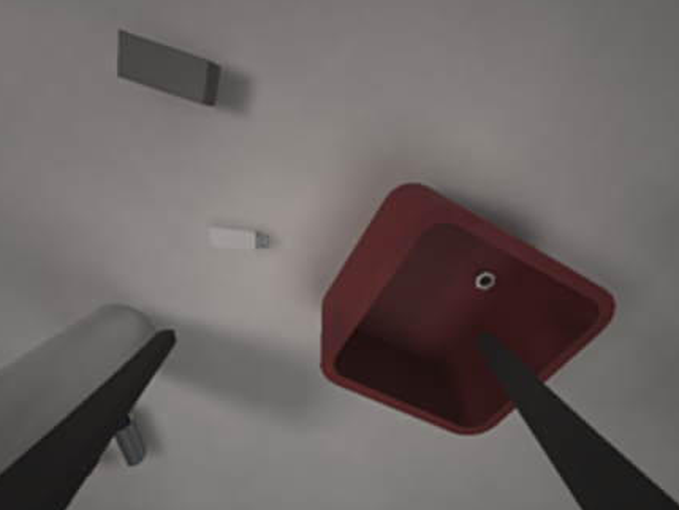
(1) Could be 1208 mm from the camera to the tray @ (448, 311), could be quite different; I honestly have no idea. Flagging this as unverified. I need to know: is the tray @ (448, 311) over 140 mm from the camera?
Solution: yes
